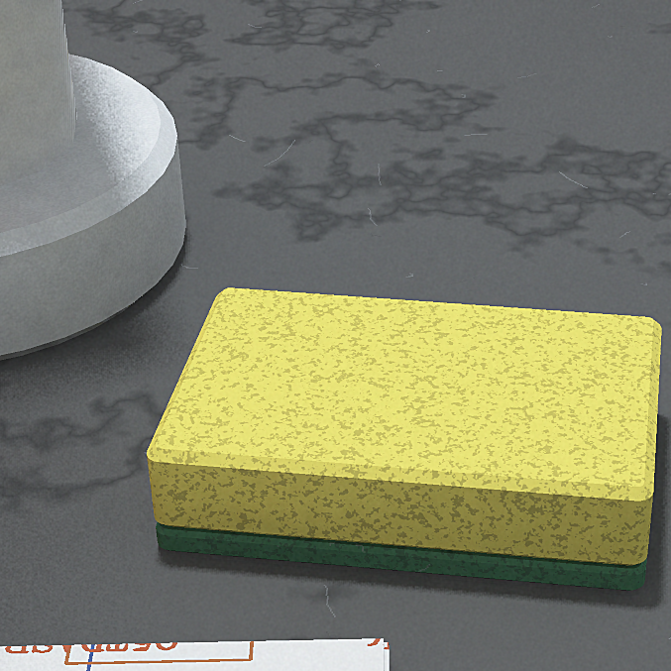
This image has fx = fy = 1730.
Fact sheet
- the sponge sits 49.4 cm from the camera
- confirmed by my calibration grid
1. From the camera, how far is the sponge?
Based on your figure, 49.4 cm.
